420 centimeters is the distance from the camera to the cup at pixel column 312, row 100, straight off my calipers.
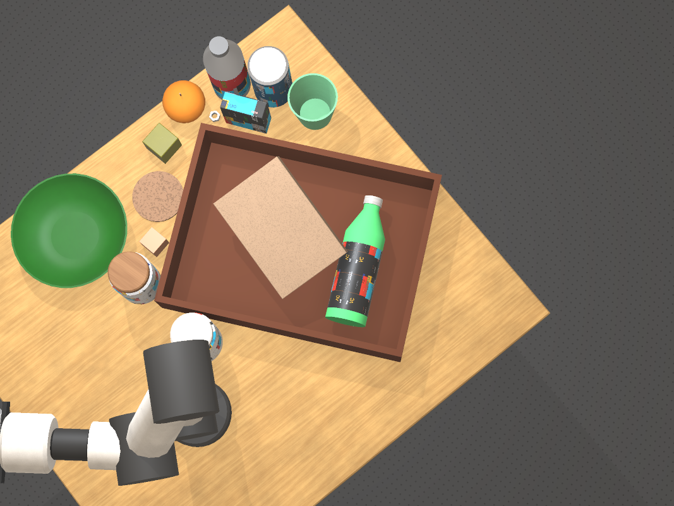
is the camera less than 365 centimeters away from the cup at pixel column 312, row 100 No
